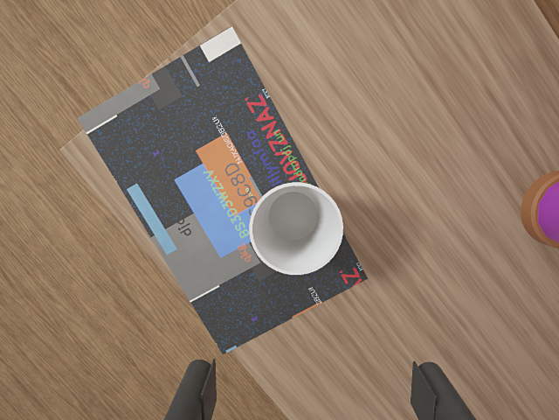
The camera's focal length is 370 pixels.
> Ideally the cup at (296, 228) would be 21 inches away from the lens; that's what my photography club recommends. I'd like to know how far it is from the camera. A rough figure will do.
17 inches.
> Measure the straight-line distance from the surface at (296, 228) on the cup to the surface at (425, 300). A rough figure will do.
7 inches.
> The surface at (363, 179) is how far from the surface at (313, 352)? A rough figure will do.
9 inches.
